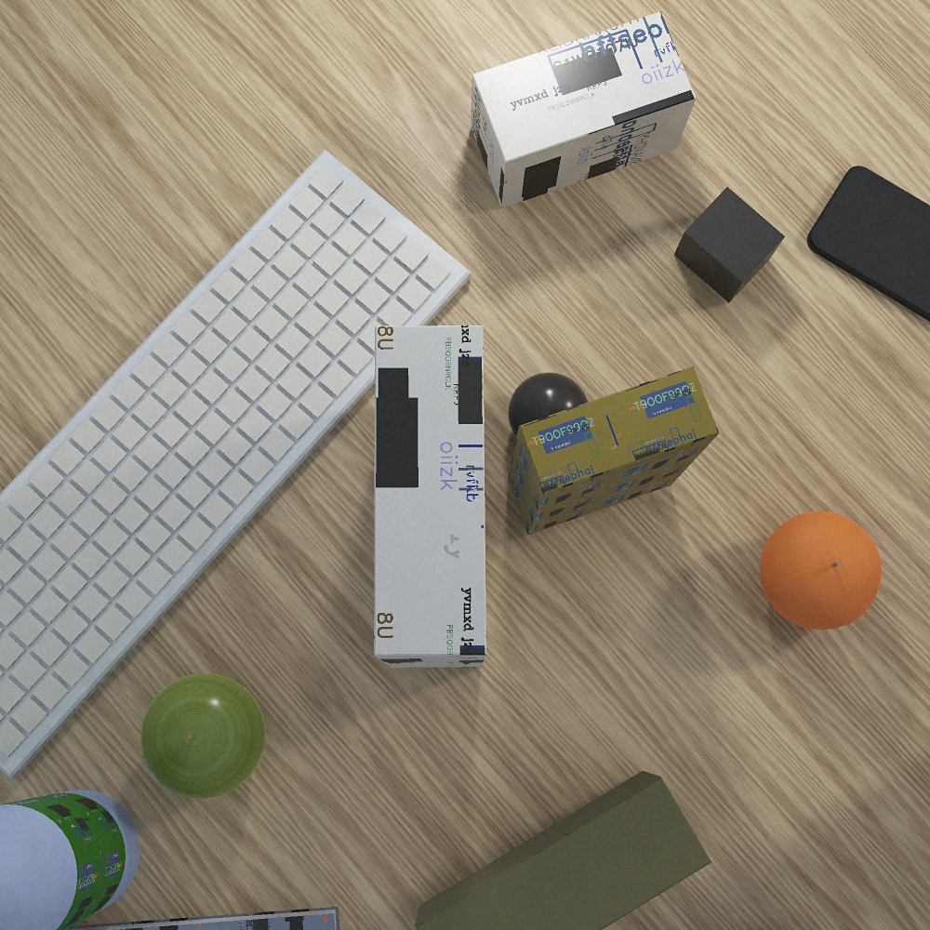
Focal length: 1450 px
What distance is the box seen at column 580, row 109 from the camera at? 897 millimeters, roughly.
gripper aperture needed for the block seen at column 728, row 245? 51 millimeters, roughly.
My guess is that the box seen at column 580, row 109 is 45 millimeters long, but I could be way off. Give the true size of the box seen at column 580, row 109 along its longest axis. 143 millimeters end to end.
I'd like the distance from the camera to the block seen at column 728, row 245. Its depth is about 920 millimeters.
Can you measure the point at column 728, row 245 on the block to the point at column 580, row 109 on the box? About 128 millimeters apart.
